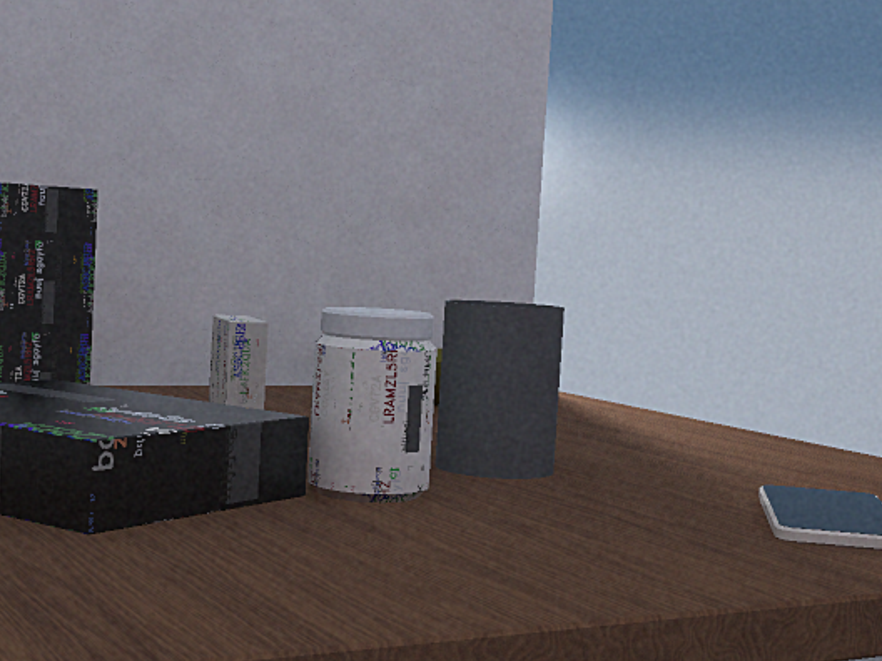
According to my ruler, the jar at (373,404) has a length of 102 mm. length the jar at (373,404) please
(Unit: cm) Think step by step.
Actual size = 10.2 cm (from the question)
There's nothing to calculate: the length is 10.2 cm.
